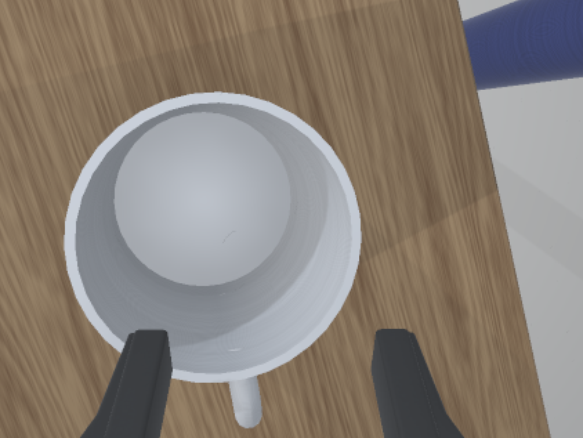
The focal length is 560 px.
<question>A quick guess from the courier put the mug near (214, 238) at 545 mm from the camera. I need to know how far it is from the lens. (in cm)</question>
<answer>About 26.6 cm.</answer>
